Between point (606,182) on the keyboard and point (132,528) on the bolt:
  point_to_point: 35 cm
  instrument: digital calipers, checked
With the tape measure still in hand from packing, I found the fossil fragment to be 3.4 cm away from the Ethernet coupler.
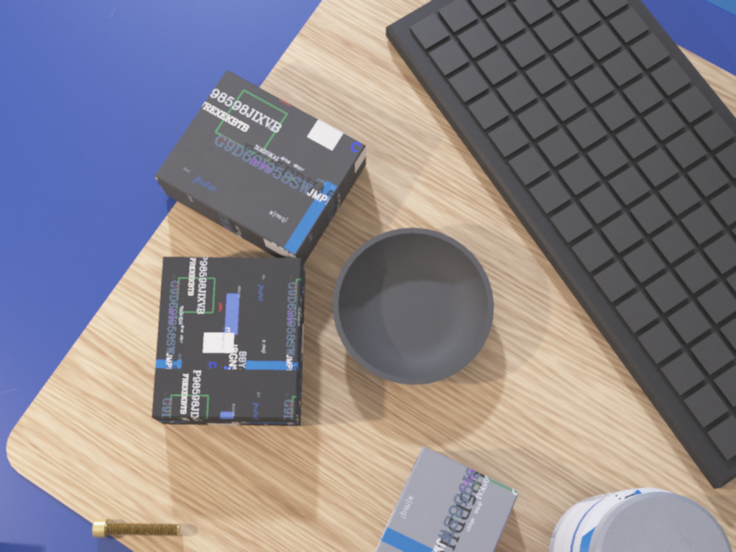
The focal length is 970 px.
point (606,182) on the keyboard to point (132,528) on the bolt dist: 35 cm
